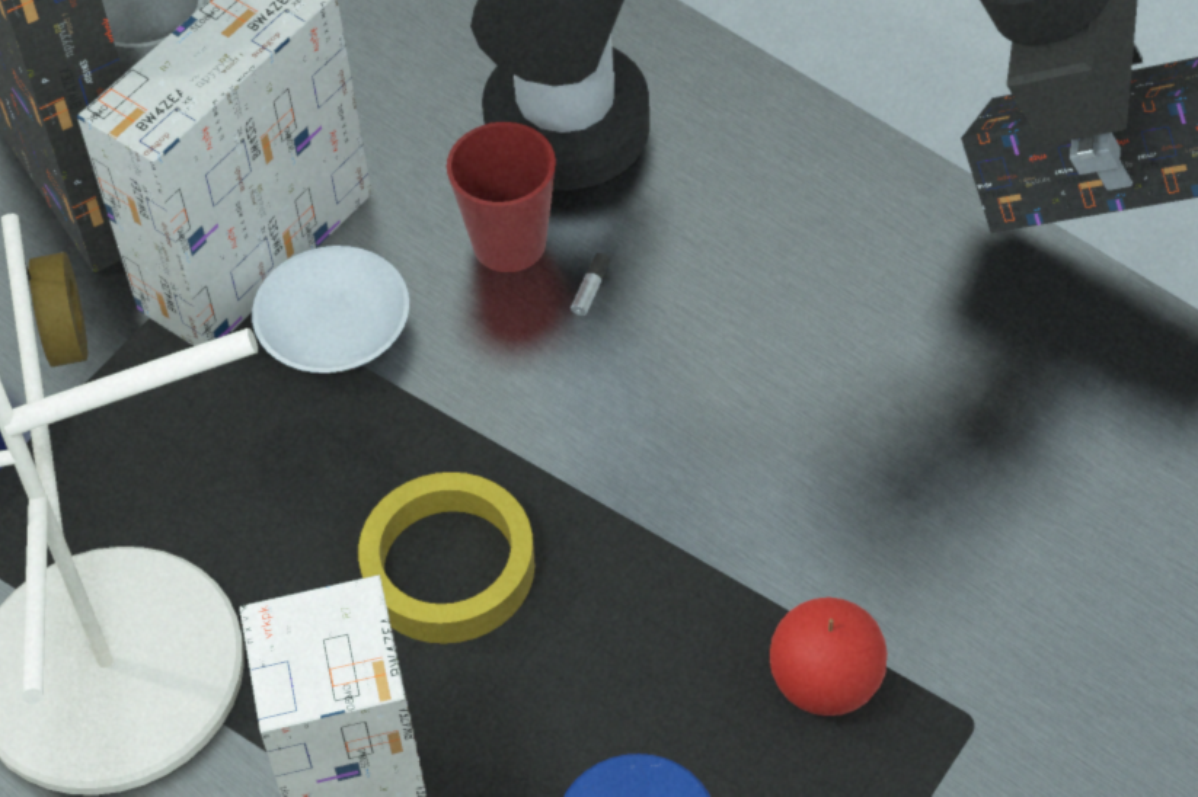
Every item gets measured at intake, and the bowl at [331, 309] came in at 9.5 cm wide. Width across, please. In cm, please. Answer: 9.5 cm.
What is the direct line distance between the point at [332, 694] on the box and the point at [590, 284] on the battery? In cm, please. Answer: 43.1 cm.
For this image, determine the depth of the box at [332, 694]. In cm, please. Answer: 117.5 cm.
